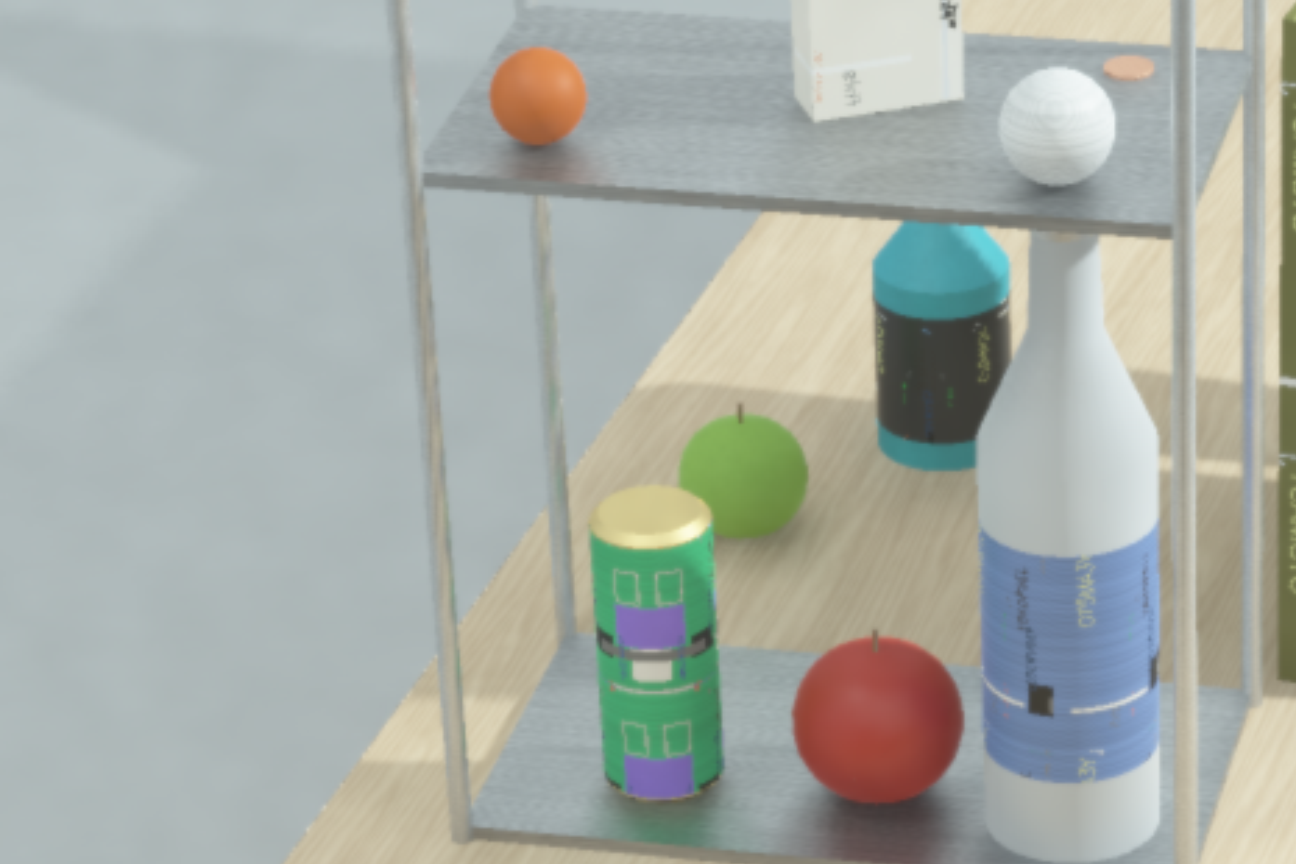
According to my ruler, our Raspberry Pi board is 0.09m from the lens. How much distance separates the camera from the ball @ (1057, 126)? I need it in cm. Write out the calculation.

Actual size ≈ 4.6 cm
Opposite edges: (999, 125), (1113, 125)
Apparent size = 1113 - 999 = 114 px
Focal length ≈ 5710 px
Distance = focal length × actual size / apparent size = 5710 × 4.6 / 114 = 230.4 cm
